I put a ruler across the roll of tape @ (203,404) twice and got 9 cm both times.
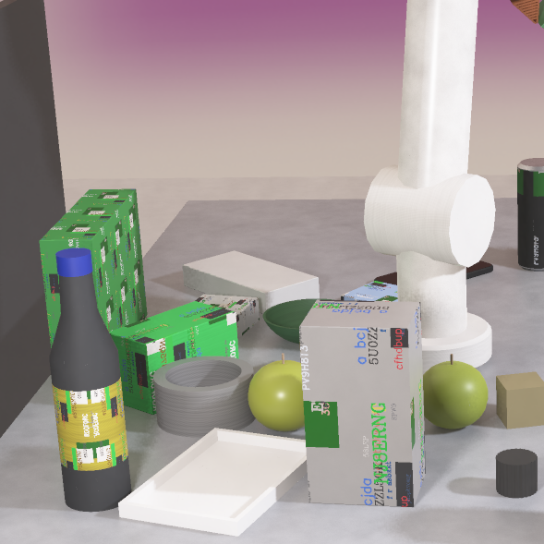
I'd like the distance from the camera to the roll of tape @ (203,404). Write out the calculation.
Real size: about 9.0 cm, as given
Edge pixels: (155, 400), (248, 392)
Size in pixels = sqrt((248 - 155)^2 + (400 - 392)^2) = 93 px
Focal length: about 1700 px
Depth = focal length * real size / size in pixels = 1700 * 9.0 / 93 = 164.5 cm
